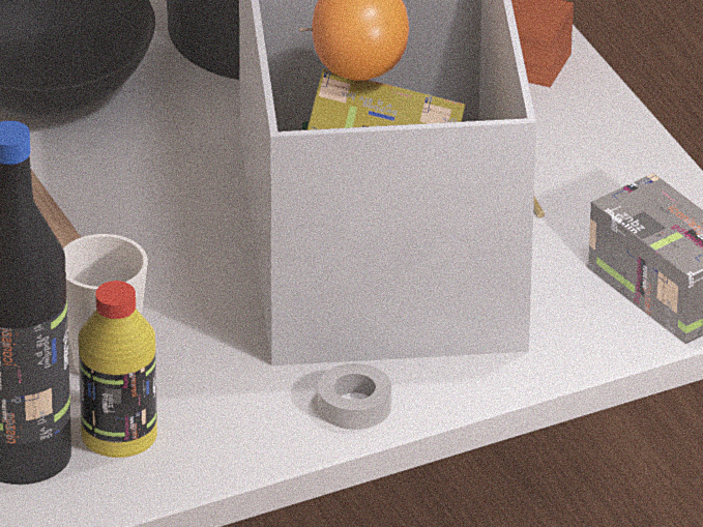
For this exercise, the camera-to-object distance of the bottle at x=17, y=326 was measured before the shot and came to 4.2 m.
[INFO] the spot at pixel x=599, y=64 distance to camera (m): 4.73
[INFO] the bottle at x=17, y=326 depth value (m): 4.2
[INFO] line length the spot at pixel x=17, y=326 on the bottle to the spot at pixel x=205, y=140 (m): 0.48
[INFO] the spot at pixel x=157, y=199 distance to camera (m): 4.58
